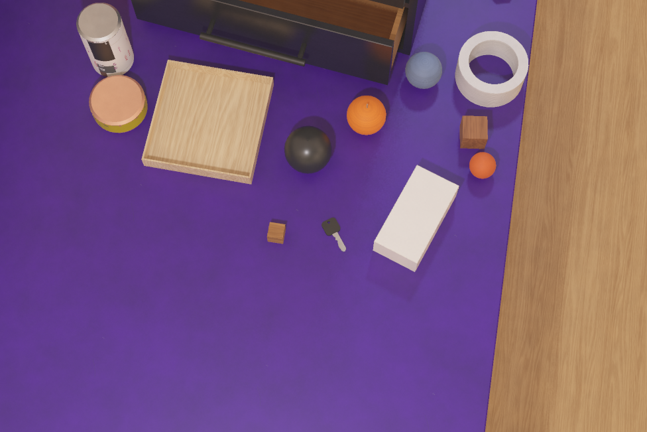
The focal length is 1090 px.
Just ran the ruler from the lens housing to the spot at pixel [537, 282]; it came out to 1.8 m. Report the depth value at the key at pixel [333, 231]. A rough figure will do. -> It's 1.3 m away.
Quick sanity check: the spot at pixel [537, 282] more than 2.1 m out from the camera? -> No.
